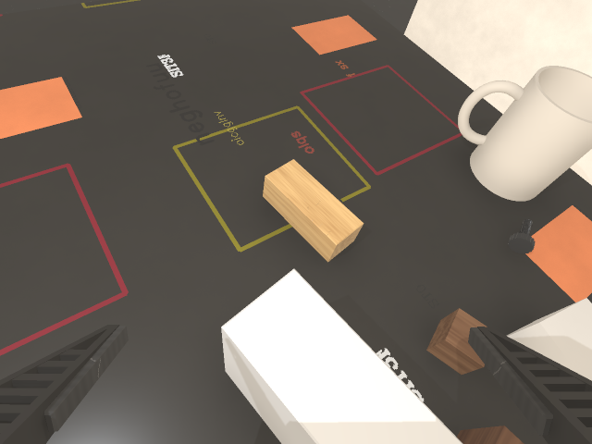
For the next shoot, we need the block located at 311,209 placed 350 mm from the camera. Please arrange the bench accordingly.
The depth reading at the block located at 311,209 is 270 mm.
